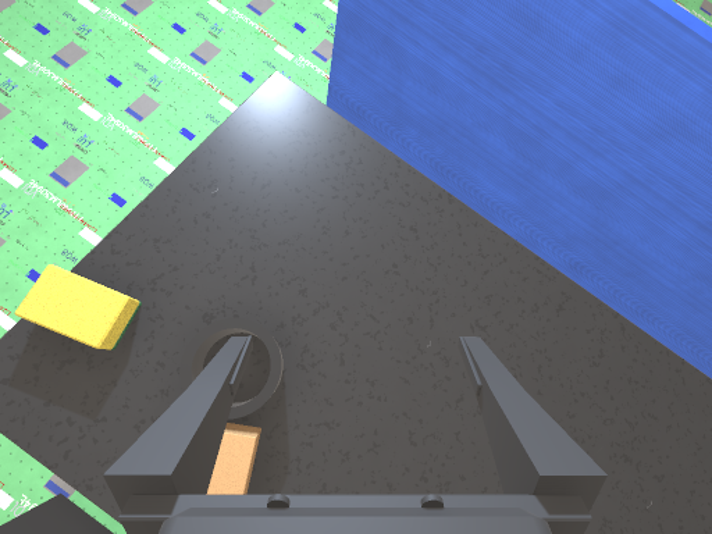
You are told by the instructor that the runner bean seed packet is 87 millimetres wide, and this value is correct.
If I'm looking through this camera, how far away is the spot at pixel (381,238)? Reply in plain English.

The z-distance from the camera to the spot at pixel (381,238) is 484 millimetres.

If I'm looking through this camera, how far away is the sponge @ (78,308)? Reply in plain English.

The range from the camera to the sponge @ (78,308) is 373 millimetres.

